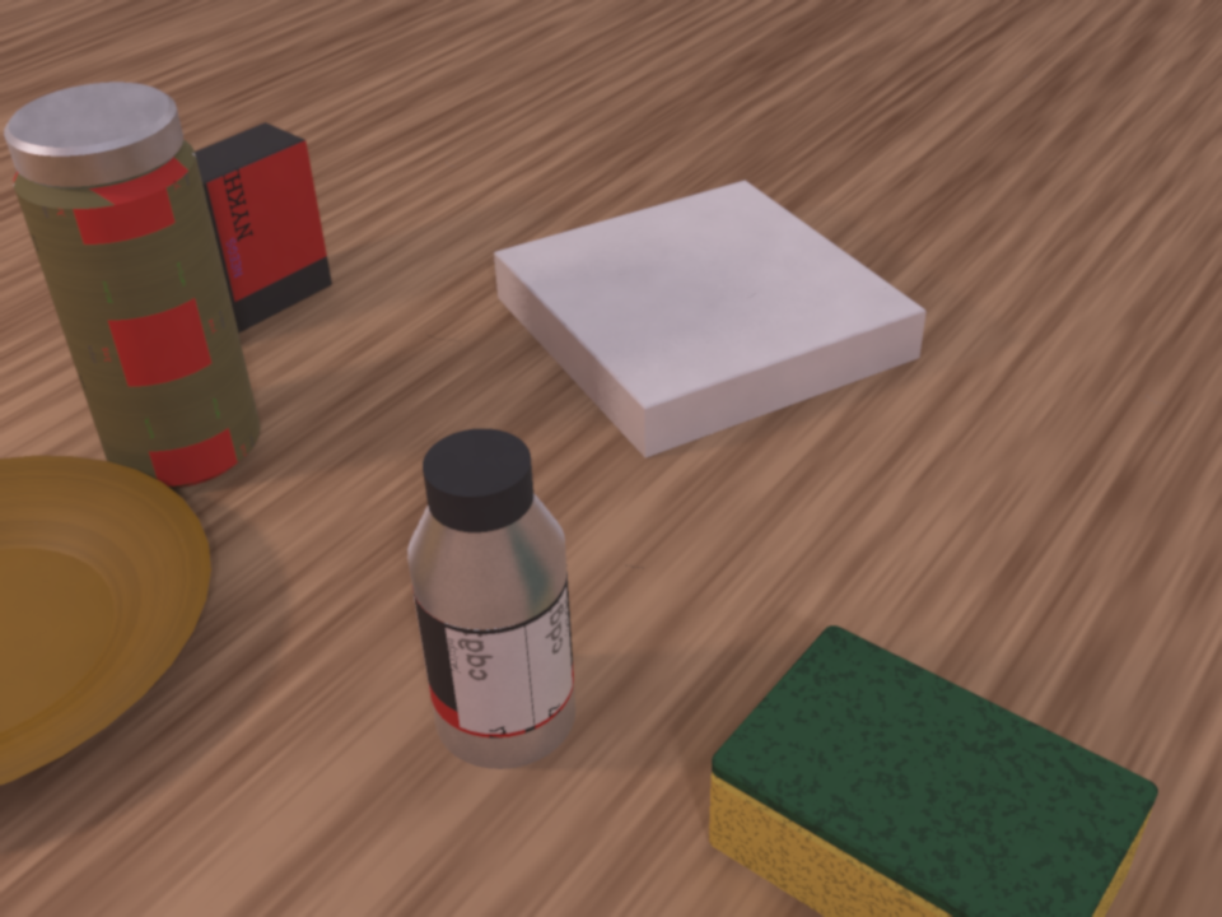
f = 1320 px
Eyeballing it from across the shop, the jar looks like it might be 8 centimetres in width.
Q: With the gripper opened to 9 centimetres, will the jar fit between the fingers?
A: Yes
